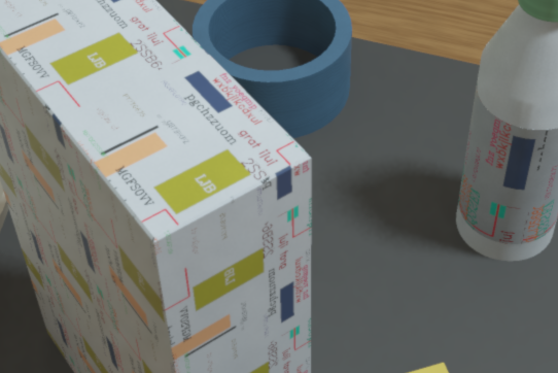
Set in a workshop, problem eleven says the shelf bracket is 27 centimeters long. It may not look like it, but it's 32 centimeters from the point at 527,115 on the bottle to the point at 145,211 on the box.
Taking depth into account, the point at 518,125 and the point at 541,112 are 1.7 centimeters apart.
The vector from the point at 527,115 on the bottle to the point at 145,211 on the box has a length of 32 centimeters.
